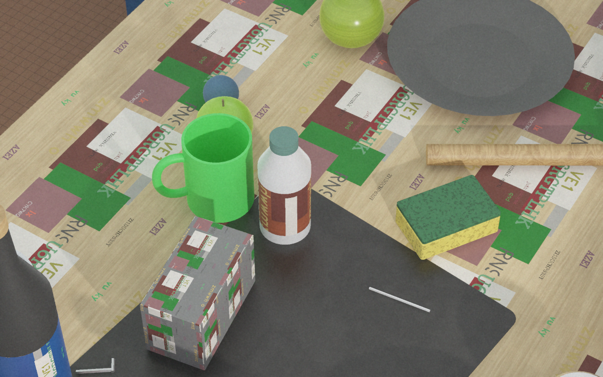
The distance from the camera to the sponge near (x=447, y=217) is 4.8 ft.
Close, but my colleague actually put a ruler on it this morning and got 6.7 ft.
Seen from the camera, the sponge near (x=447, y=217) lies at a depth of 6.7 ft.
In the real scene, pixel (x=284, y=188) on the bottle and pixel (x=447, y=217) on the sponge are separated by 0.8 ft, point to point.
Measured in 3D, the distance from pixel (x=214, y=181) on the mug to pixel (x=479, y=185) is 1.3 ft.
